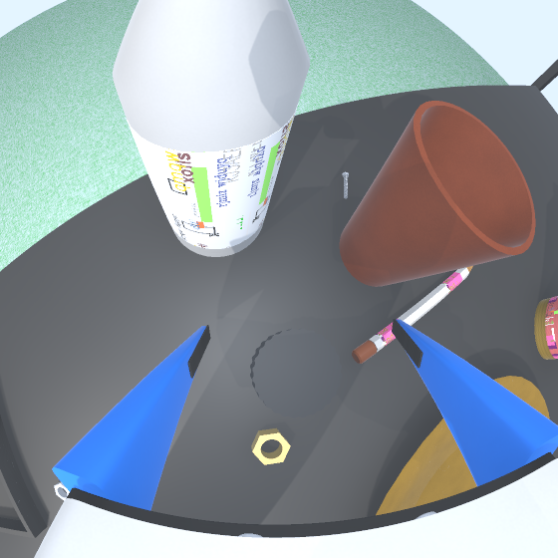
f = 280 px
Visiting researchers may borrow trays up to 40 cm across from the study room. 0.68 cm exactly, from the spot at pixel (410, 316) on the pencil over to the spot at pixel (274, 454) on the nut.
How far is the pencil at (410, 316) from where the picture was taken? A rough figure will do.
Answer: 17 cm.
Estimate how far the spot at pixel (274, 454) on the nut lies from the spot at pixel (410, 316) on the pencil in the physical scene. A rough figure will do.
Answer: About 12 cm, going by the photo. Is 0.68 cm a typo?
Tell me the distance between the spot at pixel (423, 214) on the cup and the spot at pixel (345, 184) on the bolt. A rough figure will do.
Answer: 11 cm.
